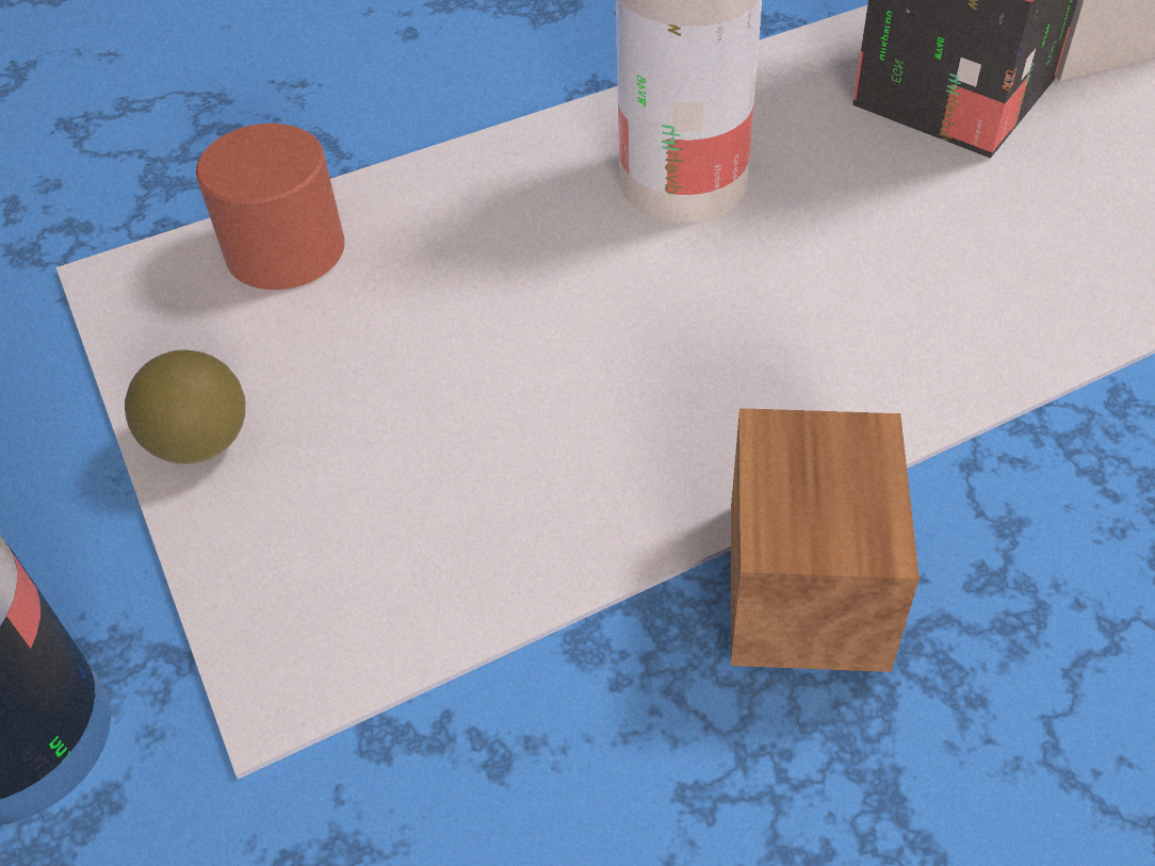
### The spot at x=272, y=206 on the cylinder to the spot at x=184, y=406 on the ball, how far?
93mm

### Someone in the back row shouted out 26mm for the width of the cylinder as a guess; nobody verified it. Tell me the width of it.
47mm

